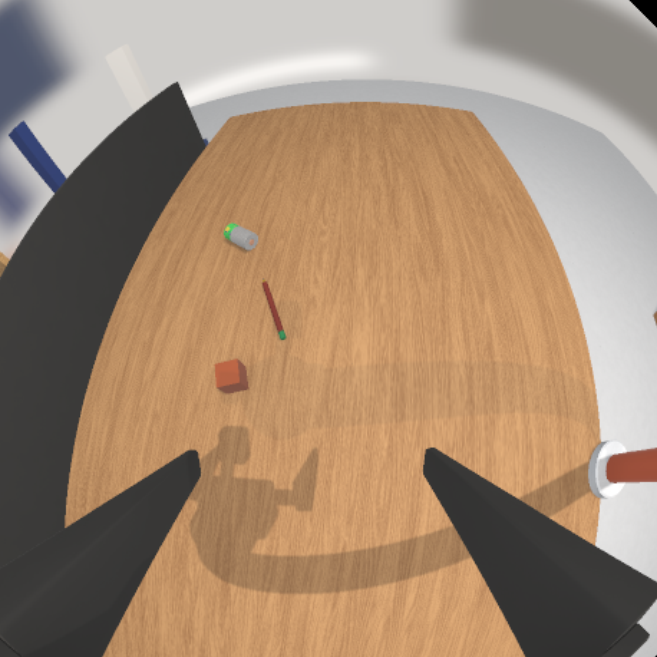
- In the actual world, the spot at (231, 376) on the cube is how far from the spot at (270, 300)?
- 135 millimetres.
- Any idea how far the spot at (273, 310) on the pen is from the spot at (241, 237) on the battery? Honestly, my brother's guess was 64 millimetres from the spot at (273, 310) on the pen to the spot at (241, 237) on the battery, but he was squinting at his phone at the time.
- 157 millimetres.
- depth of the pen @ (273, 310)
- 425 millimetres.
